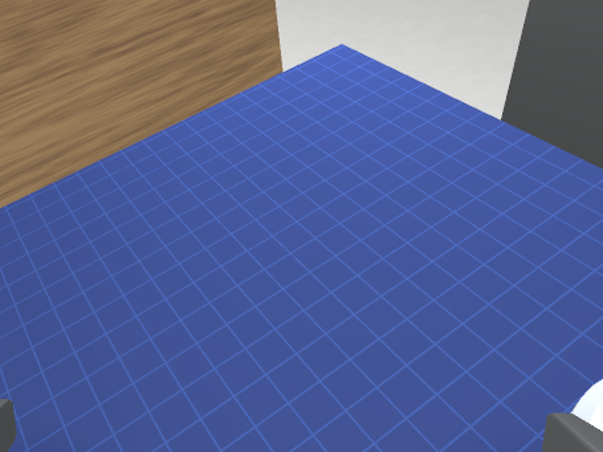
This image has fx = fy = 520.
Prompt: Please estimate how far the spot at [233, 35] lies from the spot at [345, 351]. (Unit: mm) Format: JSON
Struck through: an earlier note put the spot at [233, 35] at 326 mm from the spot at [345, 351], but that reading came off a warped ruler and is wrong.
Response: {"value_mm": 420}

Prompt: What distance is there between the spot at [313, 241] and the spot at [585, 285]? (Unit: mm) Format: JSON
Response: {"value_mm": 149}

